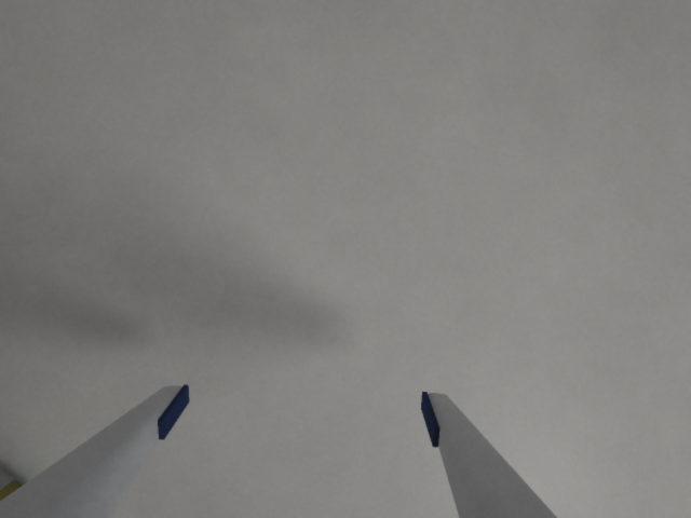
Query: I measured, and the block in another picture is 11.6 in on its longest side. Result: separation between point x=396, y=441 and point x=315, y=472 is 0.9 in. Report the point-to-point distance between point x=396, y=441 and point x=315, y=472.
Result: 0.9 in
